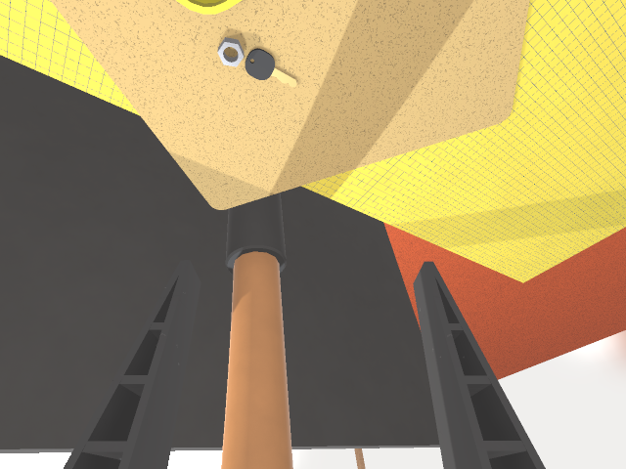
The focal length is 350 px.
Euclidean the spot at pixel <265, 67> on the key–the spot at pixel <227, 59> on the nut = 3.4 centimeters.
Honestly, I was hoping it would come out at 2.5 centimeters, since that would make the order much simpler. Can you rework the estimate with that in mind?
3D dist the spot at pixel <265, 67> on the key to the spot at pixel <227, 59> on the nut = 3.4 centimeters.
